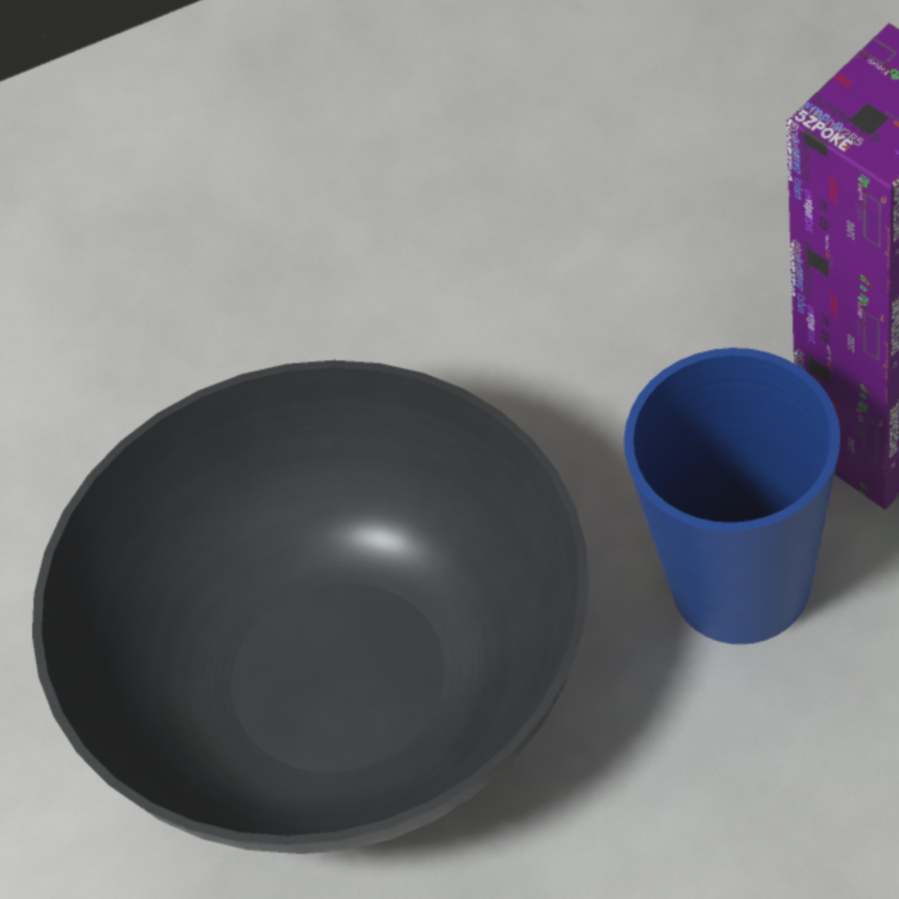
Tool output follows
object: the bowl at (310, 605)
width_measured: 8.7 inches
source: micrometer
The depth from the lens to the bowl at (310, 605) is 51.5 inches.
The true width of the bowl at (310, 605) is 8.7 inches.
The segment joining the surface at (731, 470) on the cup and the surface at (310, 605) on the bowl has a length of 7.5 inches.
